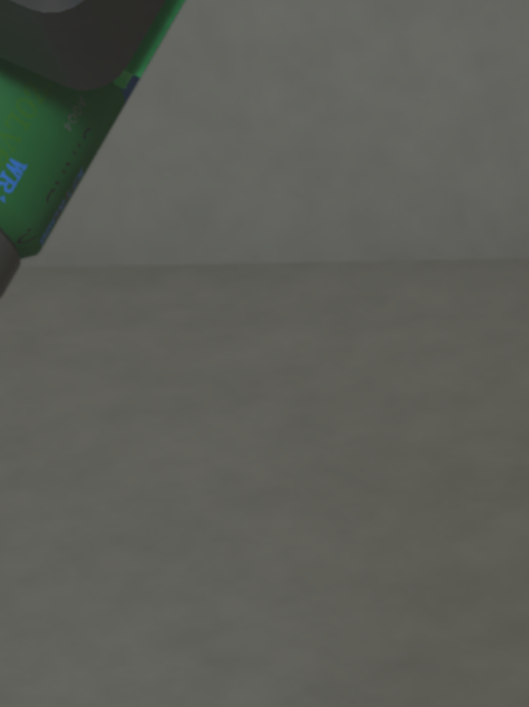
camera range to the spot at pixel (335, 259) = 368.1 cm
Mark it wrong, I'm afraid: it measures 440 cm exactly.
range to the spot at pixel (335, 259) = 440 cm
